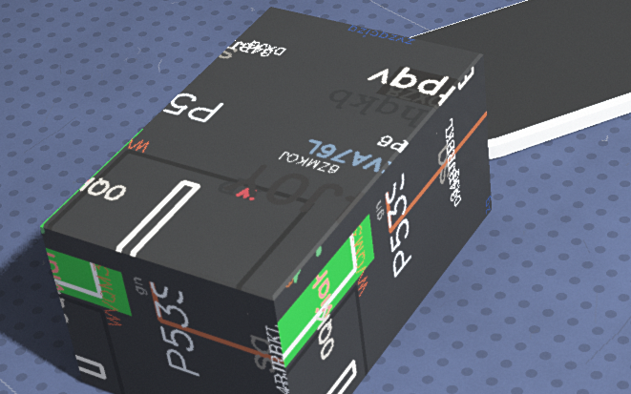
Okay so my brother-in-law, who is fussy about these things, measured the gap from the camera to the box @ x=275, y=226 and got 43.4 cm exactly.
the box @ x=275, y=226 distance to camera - 43.4 cm.
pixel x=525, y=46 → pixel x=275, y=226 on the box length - 18.3 cm.
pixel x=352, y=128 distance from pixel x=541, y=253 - 8.2 cm.
